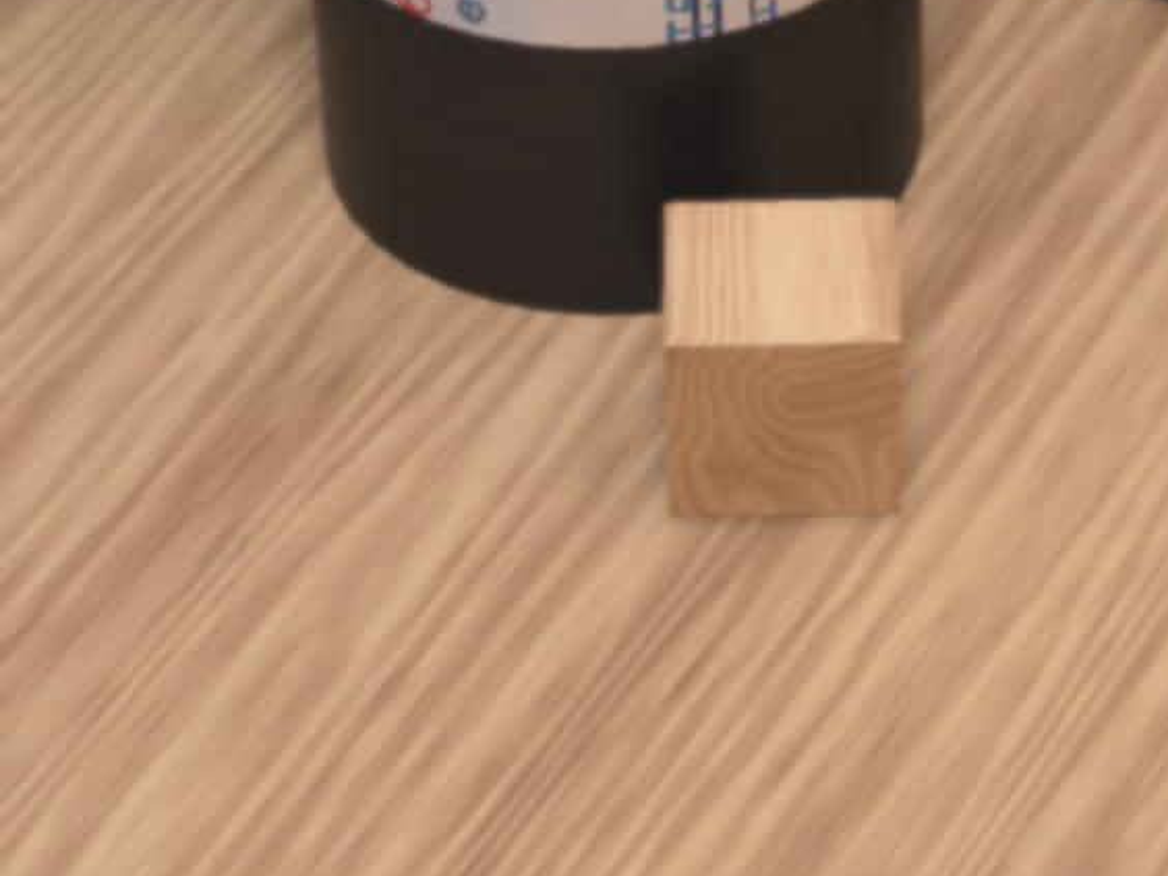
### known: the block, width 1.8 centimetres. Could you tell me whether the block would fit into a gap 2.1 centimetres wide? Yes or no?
yes

